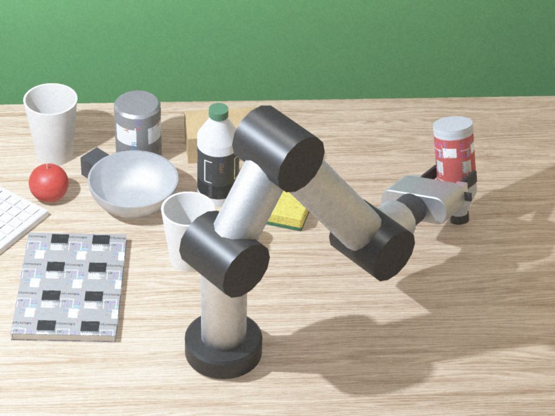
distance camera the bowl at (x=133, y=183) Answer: 2.54 m.
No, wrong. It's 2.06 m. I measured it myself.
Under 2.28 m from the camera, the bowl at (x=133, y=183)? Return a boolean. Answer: true
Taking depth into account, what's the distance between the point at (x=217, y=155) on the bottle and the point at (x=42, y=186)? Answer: 0.22 m
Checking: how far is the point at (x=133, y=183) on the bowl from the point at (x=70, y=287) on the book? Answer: I get 0.21 m.
